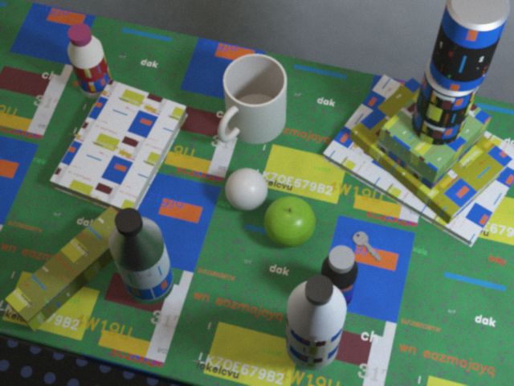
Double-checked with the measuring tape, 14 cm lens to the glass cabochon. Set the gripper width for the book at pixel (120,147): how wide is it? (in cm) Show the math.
Distance from the camera ~ 119.7 cm
Opposite edges: (82, 127), (158, 168)
Size in pixels = sqrt((158 - 82)**2 + (168 - 127)**2) = 86 px
Focal length ~ 860 px
True size = distance from the camera * size in pixels / focal length = 119.7 * 86 / 860 = 12.0 cm
